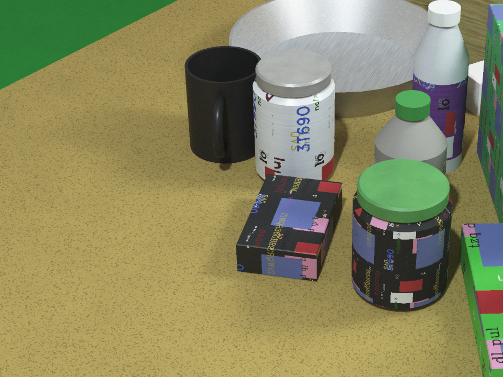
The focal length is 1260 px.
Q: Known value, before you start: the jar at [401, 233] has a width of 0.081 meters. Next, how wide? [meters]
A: 0.081 meters
